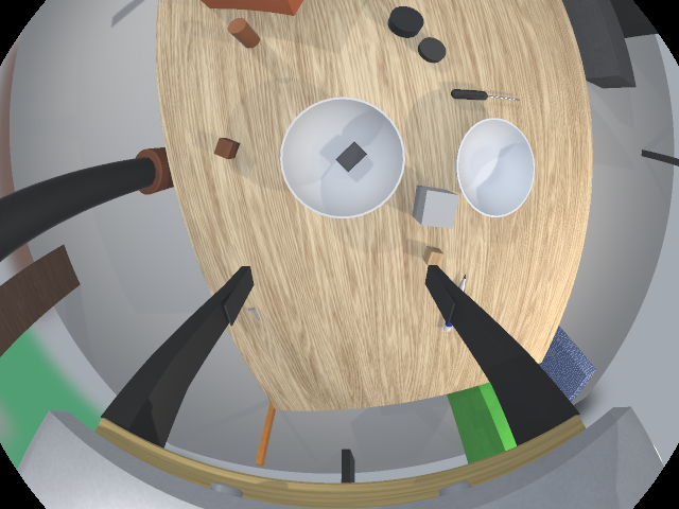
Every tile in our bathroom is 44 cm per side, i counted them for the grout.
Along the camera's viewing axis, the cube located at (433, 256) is 38.7 cm out.
